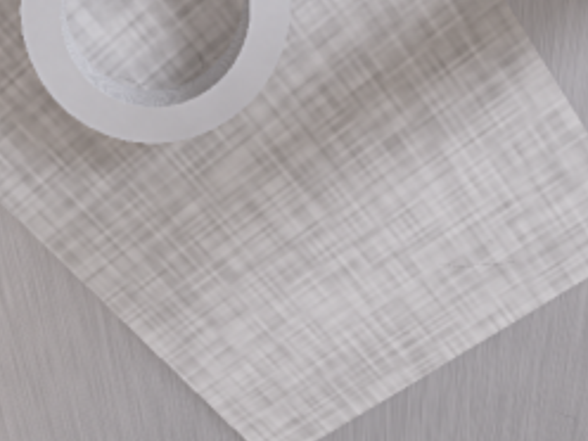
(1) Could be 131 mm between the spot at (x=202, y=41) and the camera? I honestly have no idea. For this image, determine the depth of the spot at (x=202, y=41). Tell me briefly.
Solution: Approximately 372 mm.
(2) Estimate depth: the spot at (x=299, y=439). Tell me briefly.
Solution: 483 mm from the camera.
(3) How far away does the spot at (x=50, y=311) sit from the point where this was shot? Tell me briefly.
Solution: Somewhere near 422 mm.
